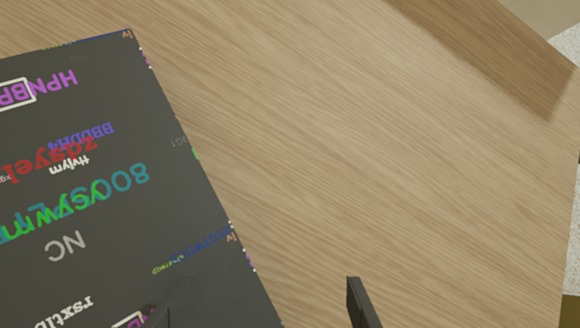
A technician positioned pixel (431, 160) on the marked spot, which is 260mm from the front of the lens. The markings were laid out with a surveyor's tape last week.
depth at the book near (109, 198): 150mm
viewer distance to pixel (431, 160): 260mm
